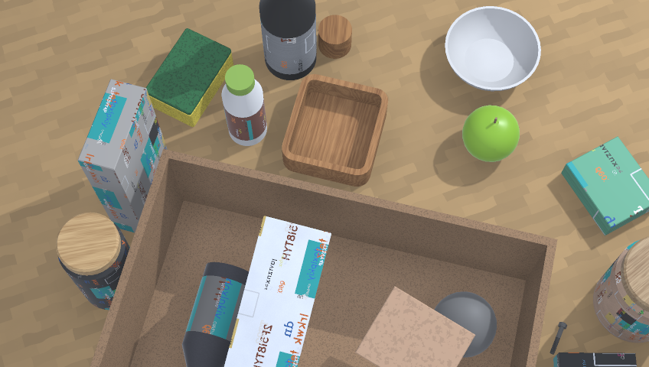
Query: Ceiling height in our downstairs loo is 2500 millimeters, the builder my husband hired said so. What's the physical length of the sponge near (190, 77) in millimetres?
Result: 99
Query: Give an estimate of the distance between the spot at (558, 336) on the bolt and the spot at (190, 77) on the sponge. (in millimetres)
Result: 491
